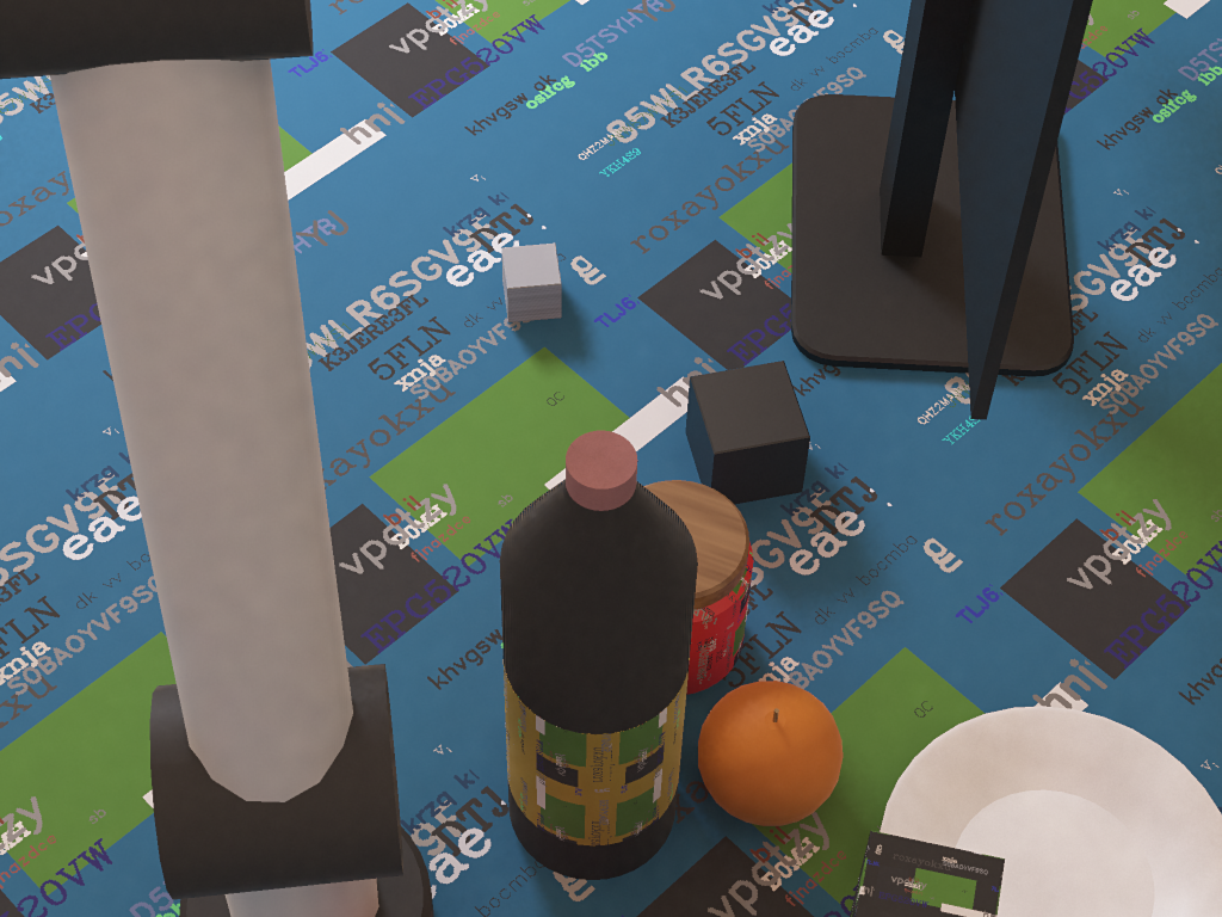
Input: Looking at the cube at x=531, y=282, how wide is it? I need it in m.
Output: 0.033 m.
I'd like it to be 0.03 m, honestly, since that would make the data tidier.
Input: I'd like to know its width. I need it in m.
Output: 0.033 m.
